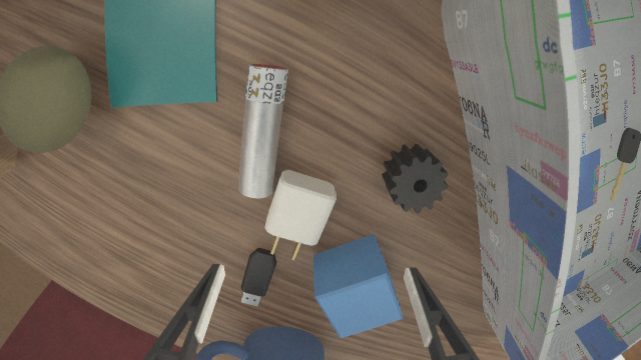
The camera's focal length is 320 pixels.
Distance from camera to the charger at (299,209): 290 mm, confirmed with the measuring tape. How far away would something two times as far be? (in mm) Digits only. 580
